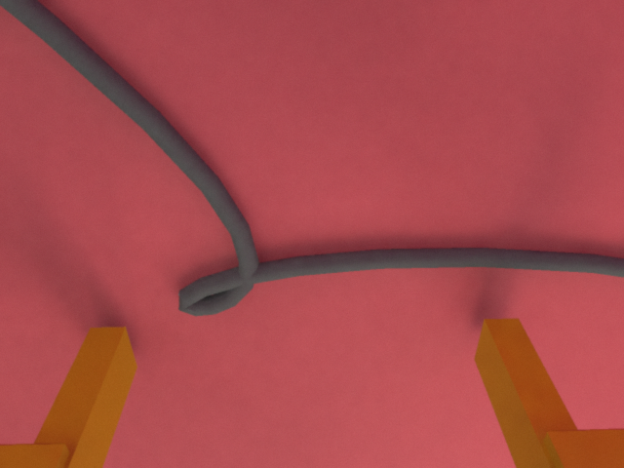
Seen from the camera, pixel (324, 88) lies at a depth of 10.7 centimeters.
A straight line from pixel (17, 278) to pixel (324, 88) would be 9.4 centimeters long.
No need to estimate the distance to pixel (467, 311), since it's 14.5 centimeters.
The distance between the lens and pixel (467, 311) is 14.5 centimeters.
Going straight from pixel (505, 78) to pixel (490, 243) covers 4.4 centimeters.
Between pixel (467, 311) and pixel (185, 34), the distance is 10.5 centimeters.
